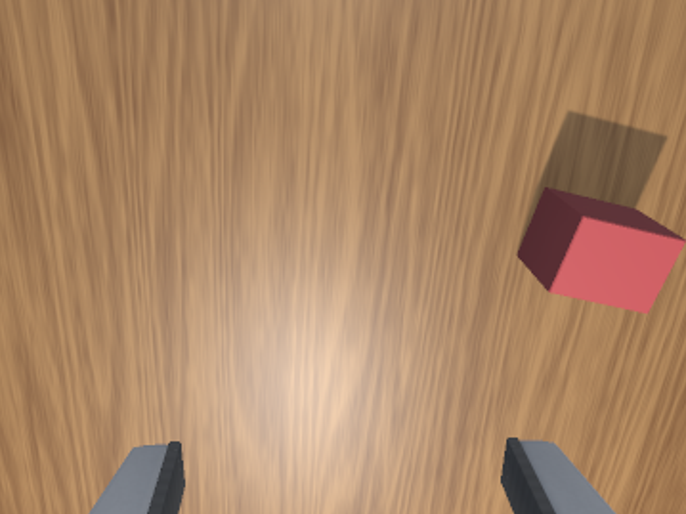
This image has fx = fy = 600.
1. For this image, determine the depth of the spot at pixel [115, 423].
0.206 metres
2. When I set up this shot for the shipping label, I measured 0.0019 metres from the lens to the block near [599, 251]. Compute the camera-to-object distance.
Roughly 0.165 metres. The 0.0019 metres figure must have the wrong number or unit.
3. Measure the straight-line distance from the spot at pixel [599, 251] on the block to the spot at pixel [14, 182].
0.165 metres
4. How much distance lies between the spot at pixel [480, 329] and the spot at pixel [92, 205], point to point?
0.129 metres
